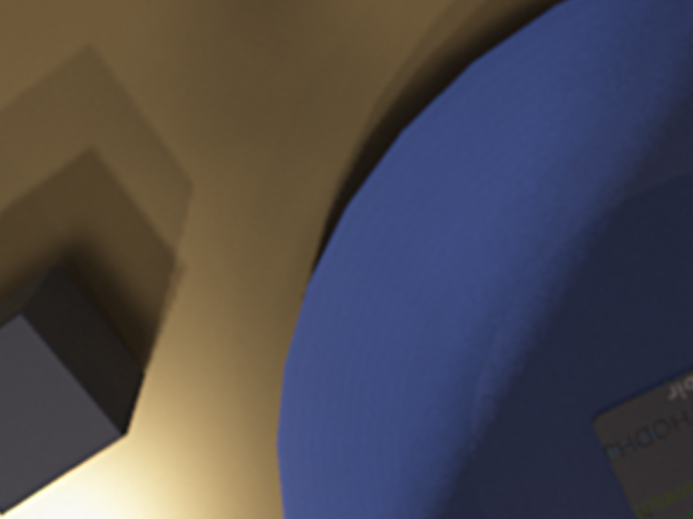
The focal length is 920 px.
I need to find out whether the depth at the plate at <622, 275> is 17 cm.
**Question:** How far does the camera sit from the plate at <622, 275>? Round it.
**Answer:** 23 cm

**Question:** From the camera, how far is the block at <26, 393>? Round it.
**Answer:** 19 cm

